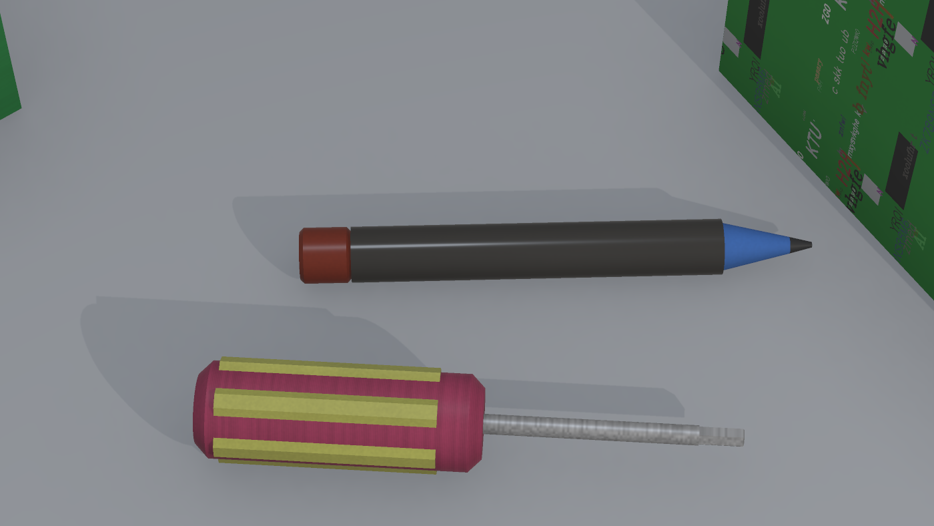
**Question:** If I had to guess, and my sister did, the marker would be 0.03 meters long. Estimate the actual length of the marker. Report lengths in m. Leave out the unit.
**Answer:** 0.12

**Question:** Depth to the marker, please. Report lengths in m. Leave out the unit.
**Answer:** 0.58

